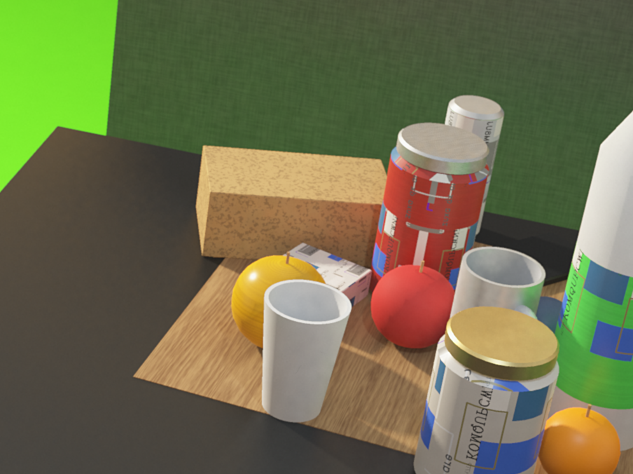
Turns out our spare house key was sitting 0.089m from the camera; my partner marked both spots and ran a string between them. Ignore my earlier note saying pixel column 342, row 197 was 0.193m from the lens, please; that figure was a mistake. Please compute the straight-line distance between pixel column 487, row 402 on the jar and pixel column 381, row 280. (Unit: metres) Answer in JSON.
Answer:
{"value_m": 0.252}
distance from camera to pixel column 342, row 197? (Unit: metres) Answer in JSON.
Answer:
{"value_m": 1.412}
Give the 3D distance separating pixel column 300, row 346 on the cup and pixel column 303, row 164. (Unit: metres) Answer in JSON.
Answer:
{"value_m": 0.344}
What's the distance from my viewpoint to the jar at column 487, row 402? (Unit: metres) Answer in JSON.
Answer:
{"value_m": 1.078}
